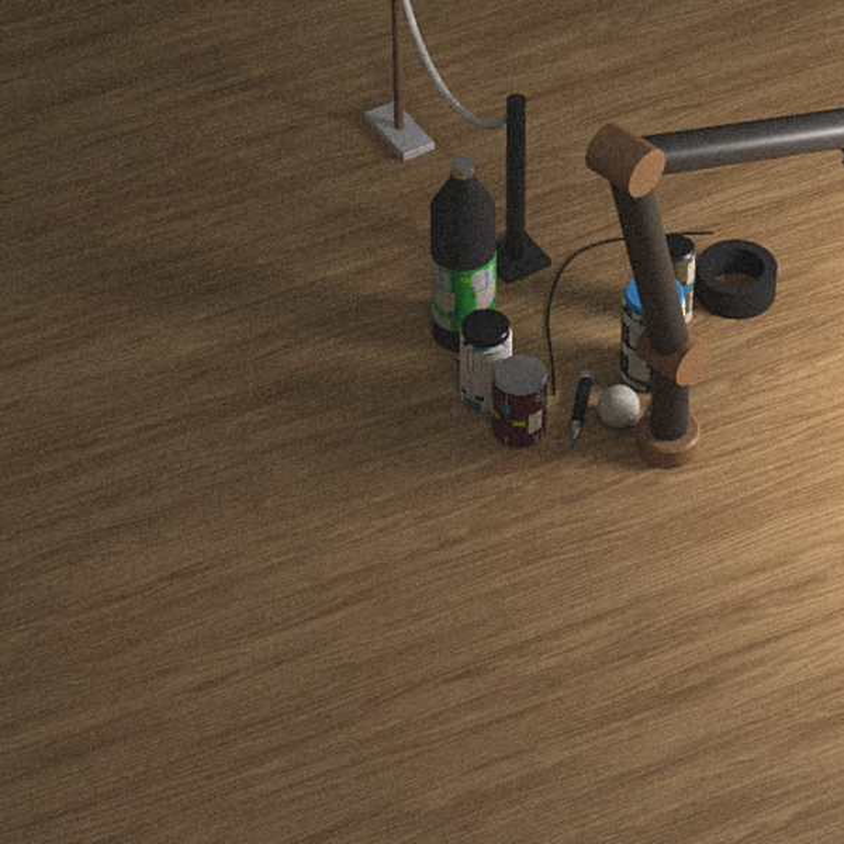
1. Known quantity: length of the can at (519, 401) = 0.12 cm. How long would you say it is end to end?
It looks closer to 0.12 m, so I'd double-check that 0.12 cm.
